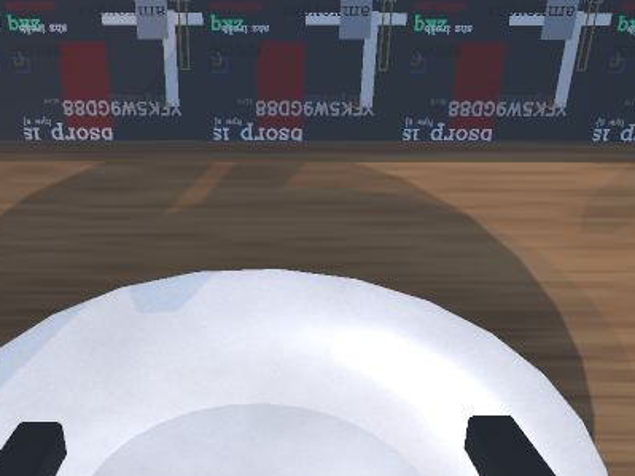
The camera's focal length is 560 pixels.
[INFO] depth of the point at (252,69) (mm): 770
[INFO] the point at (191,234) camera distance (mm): 152
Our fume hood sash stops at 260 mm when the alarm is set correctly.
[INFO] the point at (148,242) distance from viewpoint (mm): 152
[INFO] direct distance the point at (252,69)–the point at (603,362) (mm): 673
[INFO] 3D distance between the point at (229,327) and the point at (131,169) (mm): 49
